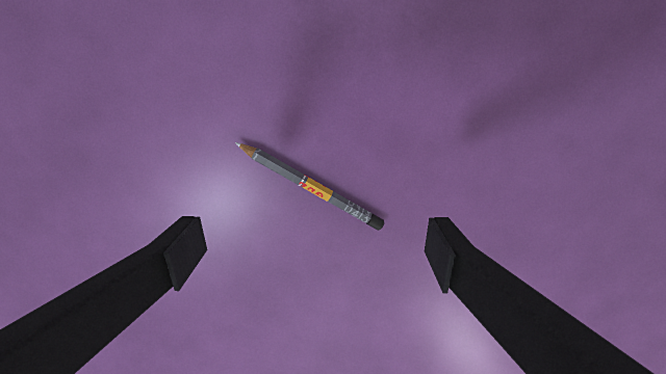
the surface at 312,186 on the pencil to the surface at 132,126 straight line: 110 millimeters
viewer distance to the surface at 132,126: 167 millimeters
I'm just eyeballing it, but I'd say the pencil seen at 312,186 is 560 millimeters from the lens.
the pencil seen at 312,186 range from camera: 173 millimeters
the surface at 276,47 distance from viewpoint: 152 millimeters
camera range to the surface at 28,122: 166 millimeters
